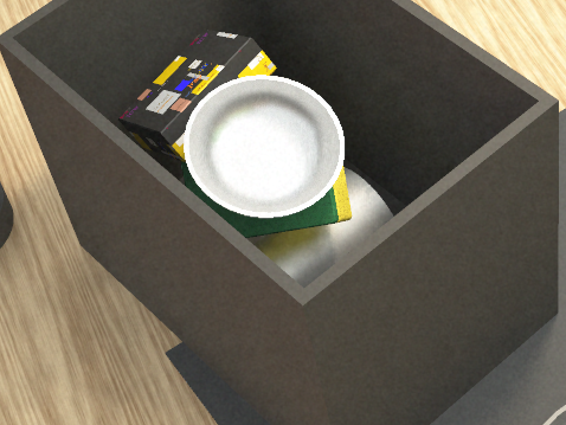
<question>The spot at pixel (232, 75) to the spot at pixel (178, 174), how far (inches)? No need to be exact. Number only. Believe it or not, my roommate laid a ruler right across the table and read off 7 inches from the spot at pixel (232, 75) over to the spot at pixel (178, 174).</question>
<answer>7</answer>
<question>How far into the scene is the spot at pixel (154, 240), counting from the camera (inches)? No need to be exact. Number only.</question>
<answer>37</answer>
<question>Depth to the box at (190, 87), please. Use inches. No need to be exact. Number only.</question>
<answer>39</answer>
